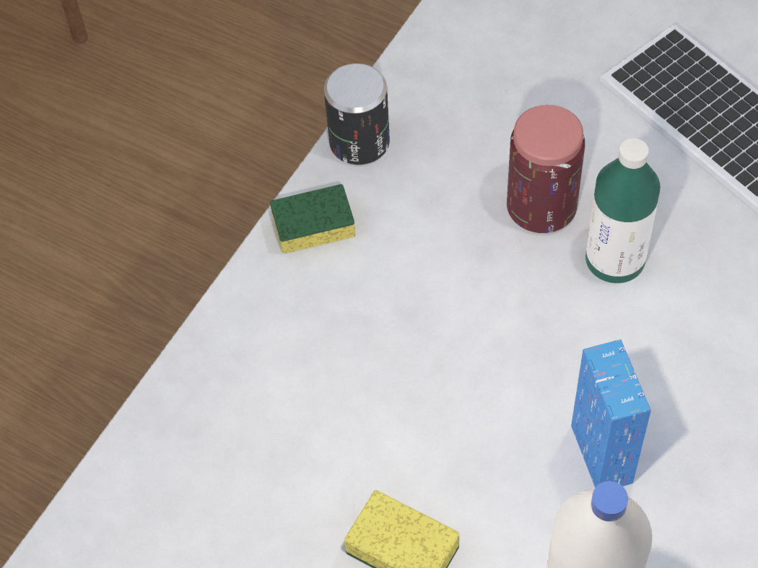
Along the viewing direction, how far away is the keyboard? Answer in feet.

6

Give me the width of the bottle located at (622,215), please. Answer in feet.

0.2

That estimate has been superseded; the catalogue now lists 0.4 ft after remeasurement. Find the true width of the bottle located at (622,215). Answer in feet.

0.4

